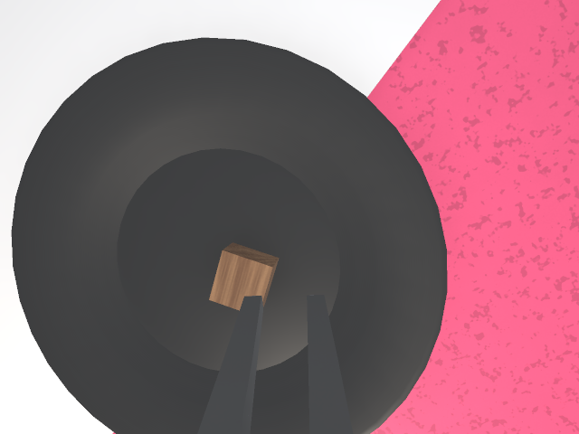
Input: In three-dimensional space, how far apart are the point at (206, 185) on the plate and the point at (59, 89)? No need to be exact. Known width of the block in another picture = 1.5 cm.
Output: About 9 cm apart.
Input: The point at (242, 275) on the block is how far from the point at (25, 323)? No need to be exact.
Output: 15 cm or so.
